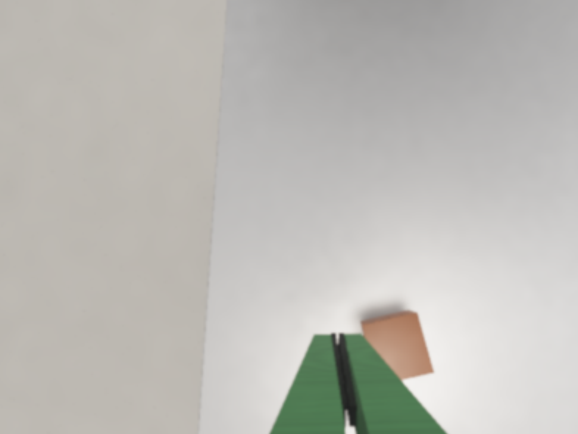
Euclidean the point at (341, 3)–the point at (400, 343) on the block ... 0.431 meters
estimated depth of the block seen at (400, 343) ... 0.362 meters
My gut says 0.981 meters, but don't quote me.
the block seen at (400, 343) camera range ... 0.362 meters
